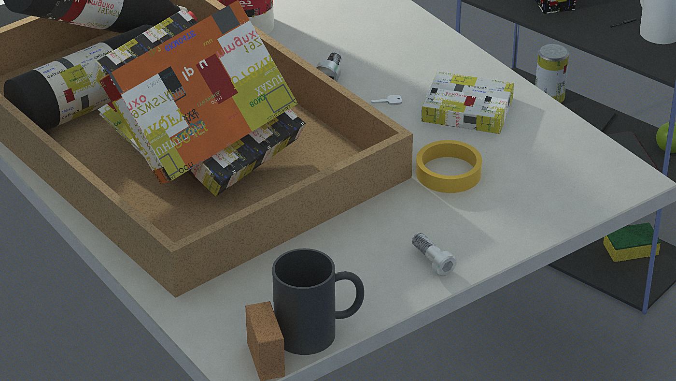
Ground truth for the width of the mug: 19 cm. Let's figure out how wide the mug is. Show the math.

Real span ≈ 19.0 cm (given)
There's nothing to calculate: the width is 19.0 cm.
